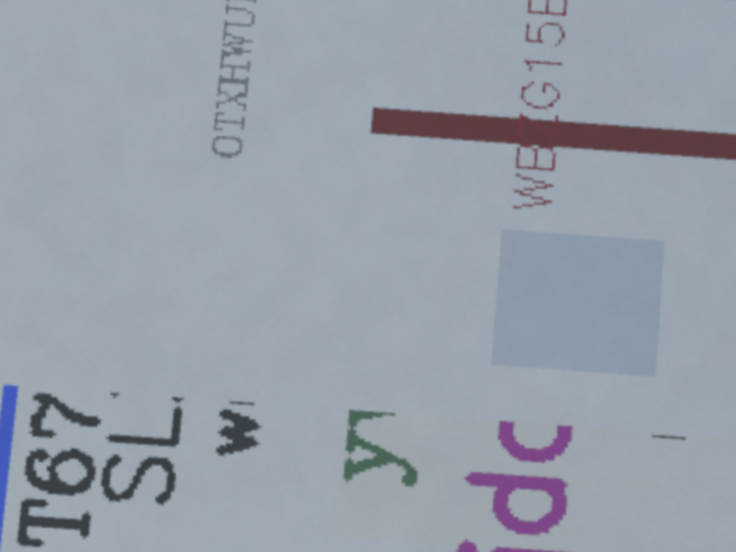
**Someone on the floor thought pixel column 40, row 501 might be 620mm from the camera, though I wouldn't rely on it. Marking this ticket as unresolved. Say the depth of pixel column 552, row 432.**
About 731mm.

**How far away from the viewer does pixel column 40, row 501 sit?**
About 727mm.

